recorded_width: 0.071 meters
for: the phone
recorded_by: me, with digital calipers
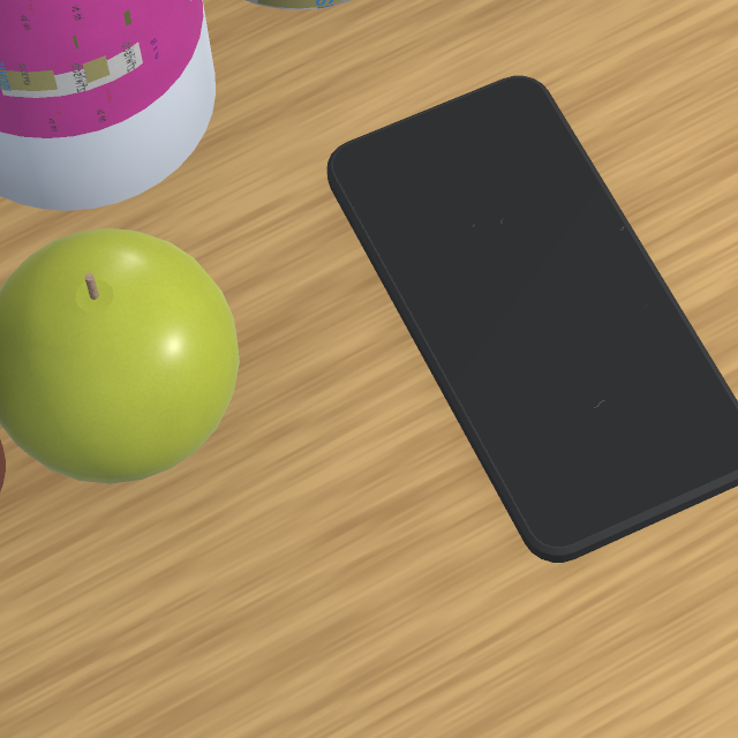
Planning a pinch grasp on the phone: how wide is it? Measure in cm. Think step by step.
Real size = 7.1 cm (given)
No estimate is needed, so the answer is 7.1 cm.
